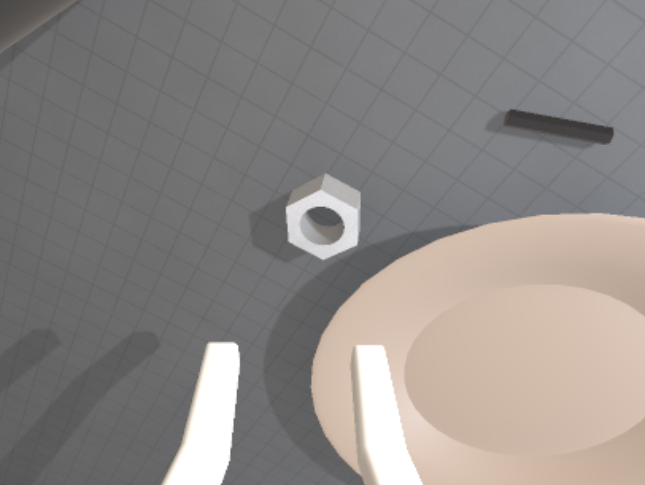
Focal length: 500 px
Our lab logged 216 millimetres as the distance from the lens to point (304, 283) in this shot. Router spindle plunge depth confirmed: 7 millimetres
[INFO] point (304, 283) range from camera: 216 millimetres
